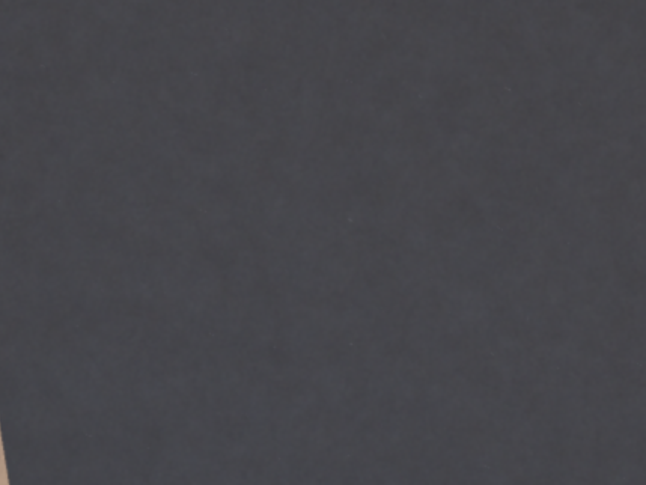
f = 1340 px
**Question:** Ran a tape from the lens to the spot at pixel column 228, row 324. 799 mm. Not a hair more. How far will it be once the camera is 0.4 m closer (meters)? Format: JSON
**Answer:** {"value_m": 0.399}

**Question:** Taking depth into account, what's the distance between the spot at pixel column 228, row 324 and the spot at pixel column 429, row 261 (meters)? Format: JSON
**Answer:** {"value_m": 0.129}

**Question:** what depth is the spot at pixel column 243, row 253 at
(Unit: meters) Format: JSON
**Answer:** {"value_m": 0.773}

